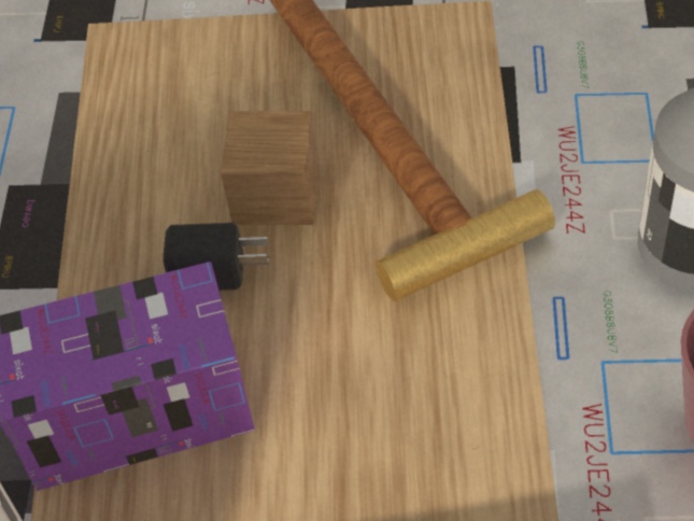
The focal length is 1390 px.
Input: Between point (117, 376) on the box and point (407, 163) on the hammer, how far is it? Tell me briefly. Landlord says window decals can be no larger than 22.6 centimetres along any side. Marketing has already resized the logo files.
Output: Around 24.1 centimetres.
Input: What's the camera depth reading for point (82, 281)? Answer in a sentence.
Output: The camera is 85.4 centimetres from point (82, 281).
